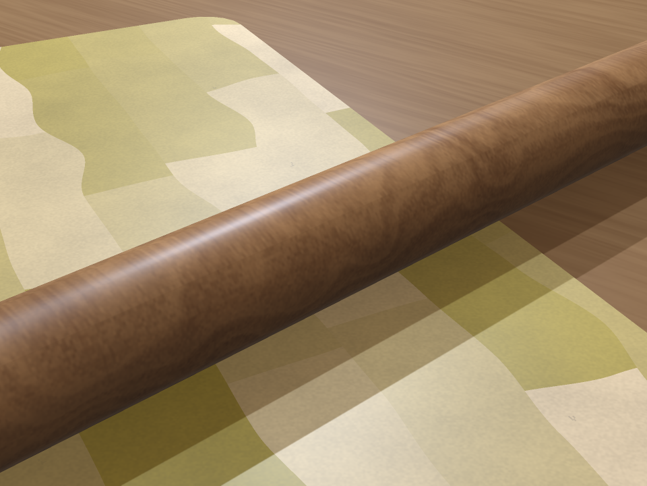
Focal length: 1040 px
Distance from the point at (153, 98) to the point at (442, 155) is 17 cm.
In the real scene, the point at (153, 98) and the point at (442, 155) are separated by 17 cm, point to point.
